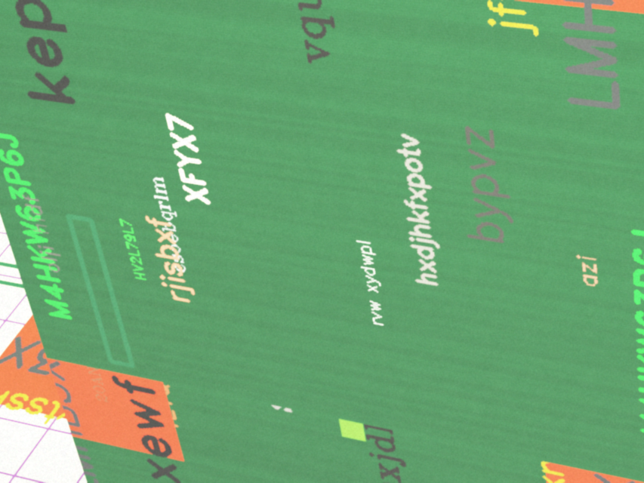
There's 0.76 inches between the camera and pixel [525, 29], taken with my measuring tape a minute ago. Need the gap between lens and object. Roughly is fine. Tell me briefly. I think there's been a mix-up: it looks like 15 inches, not 0.76 inches.
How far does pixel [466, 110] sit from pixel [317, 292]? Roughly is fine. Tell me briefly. It's about 3 inches.
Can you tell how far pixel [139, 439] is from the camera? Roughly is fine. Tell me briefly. Pixel [139, 439] sits about 21 inches away.
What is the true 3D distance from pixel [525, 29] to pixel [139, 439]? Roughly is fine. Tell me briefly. Approximately 8 inches.
